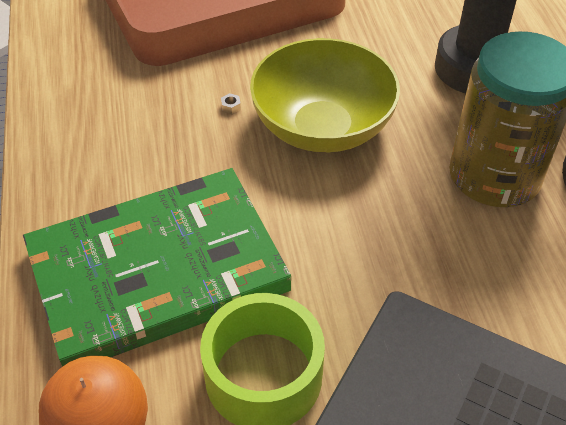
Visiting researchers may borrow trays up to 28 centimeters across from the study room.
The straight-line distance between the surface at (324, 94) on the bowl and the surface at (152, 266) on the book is 28 centimeters.
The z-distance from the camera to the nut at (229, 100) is 83 centimeters.
